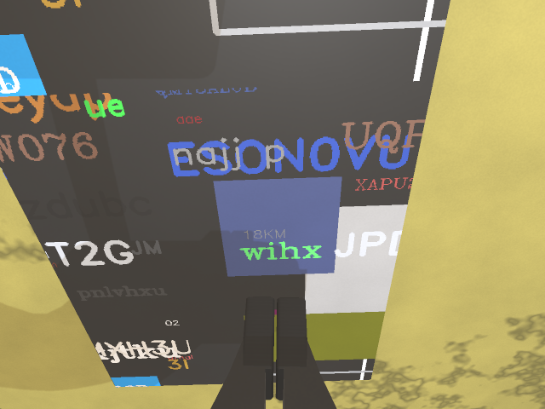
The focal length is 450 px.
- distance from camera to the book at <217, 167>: 17 cm
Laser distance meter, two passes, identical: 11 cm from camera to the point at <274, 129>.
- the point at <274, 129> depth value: 11 cm
